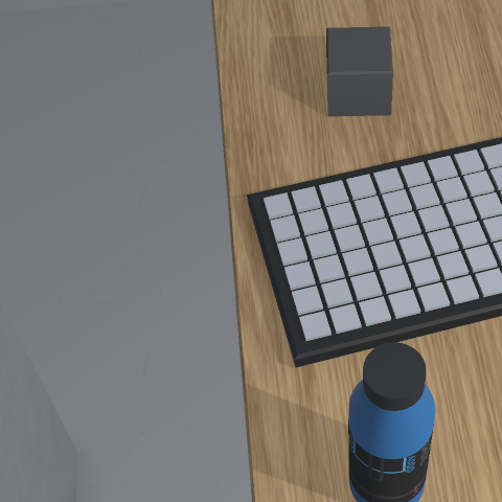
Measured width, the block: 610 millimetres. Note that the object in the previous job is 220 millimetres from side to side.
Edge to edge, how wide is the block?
610 millimetres can't be right. It looks like about 44 millimetres.
